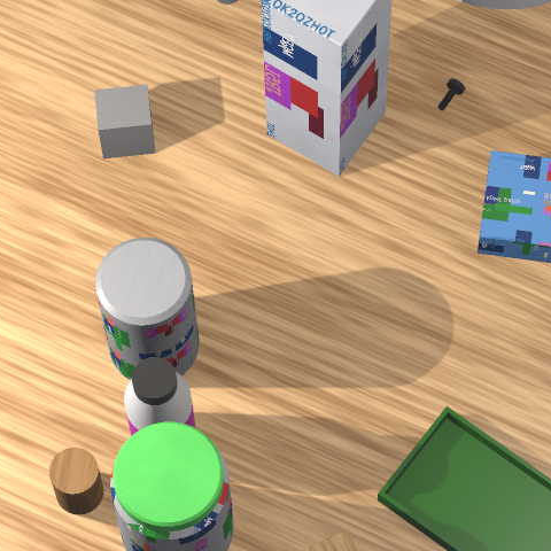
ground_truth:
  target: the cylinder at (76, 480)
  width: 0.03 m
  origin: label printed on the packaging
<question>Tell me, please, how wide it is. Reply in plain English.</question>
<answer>The width of the cylinder at (76, 480) is 0.03 m.</answer>
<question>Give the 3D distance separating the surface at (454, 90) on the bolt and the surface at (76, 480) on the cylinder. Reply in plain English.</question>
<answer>The direct distance between the surface at (454, 90) on the bolt and the surface at (76, 480) on the cylinder works out to 0.39 m.</answer>
